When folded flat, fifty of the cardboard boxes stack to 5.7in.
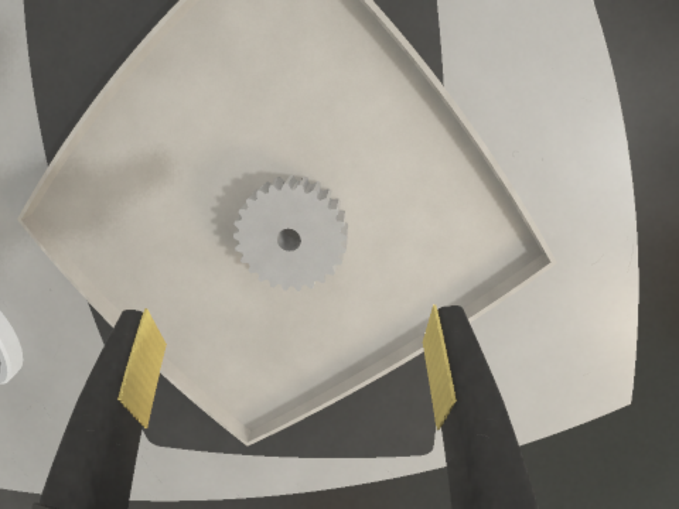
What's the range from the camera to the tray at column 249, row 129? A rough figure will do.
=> Roughly 8in.
